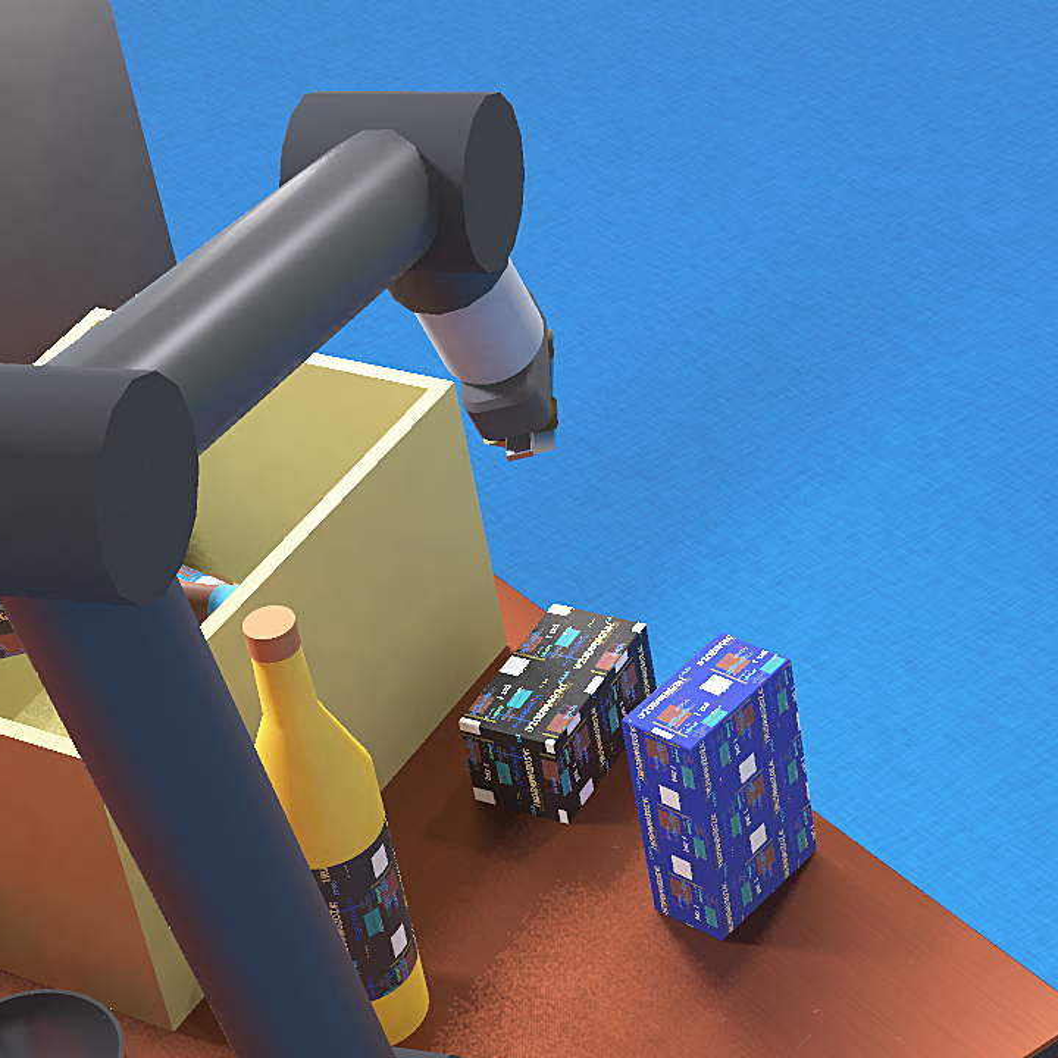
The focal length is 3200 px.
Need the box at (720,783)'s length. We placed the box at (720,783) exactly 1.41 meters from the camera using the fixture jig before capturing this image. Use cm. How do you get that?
Depth ≈ 141.0 cm (given)
Edge pixels: (700, 651), (739, 923)
Apparent span = sqrt((739 - 700)^2 + (923 - 651)^2) = 275 px
True span = depth * apparent span / focal length = 141.0 * 275 / 3200 = 12.1 cm
